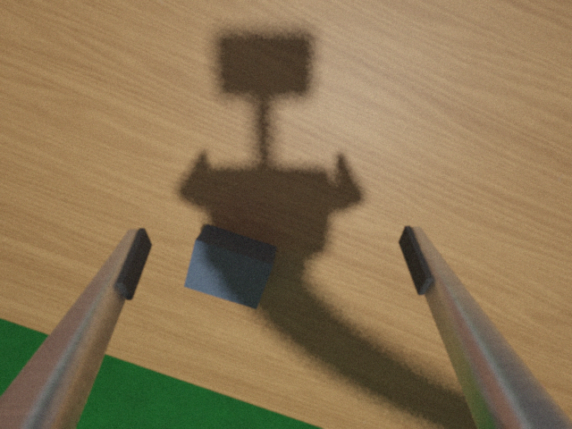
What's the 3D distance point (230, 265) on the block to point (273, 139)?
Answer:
The 3D distance between point (230, 265) on the block and point (273, 139) comes to 9.8 cm.
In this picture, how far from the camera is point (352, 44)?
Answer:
The z-distance from the camera to point (352, 44) is 19.4 cm.
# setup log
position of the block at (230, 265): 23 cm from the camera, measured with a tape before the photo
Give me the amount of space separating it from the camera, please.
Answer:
The distance from the camera to the block at (230, 265) is 23 cm.
